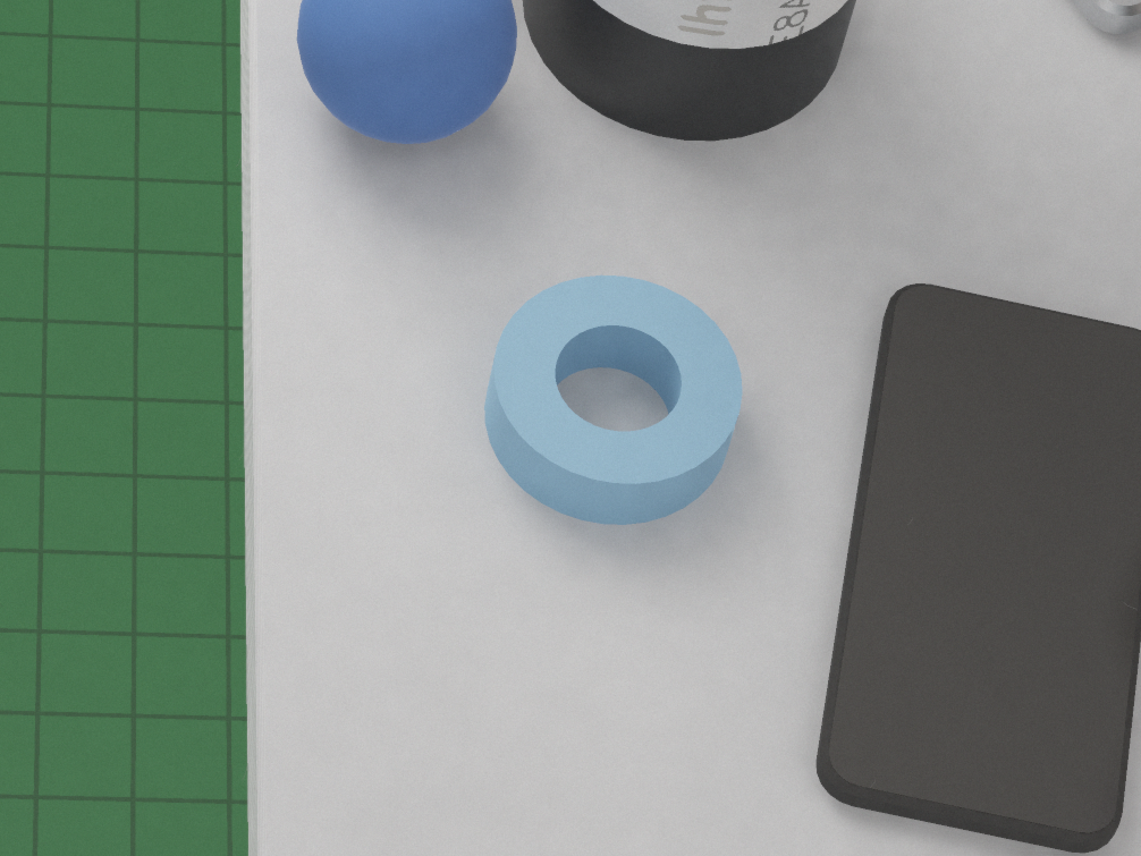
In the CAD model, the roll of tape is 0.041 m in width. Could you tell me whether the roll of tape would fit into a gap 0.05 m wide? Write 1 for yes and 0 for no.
1
